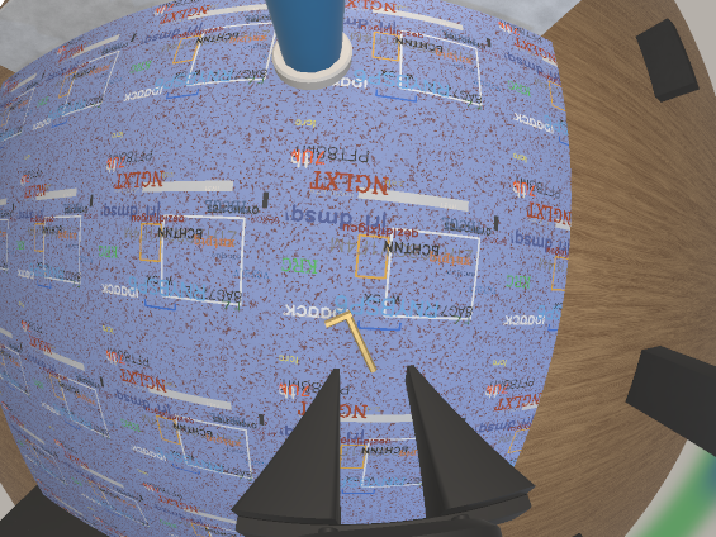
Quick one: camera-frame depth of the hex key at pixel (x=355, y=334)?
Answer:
about 300 mm
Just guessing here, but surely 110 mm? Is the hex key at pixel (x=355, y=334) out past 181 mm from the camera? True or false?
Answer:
true
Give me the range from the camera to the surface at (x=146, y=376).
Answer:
about 292 mm
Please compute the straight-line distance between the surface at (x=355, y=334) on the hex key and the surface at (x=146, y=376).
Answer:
about 280 mm
